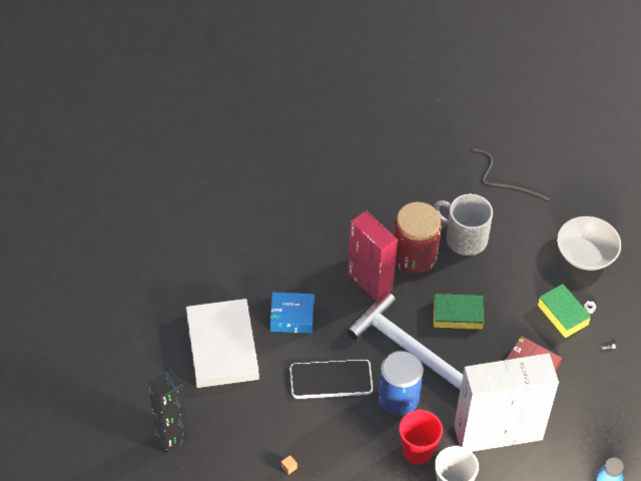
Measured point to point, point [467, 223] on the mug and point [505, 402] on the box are 0.51 metres apart.
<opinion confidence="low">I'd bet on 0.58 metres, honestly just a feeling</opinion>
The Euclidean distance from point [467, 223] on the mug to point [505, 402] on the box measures 0.51 metres.
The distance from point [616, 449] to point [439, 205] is 0.58 metres.
